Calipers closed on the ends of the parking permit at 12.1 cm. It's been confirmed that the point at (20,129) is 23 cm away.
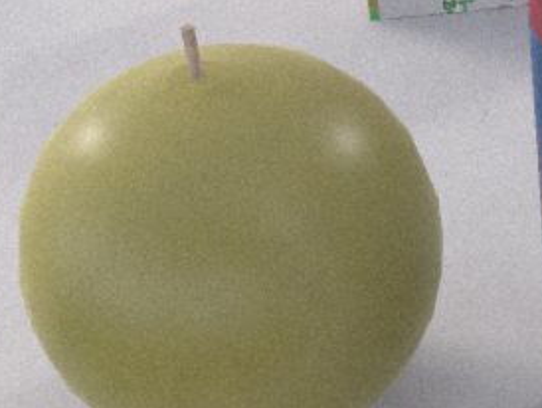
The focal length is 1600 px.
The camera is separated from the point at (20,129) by 23 cm.
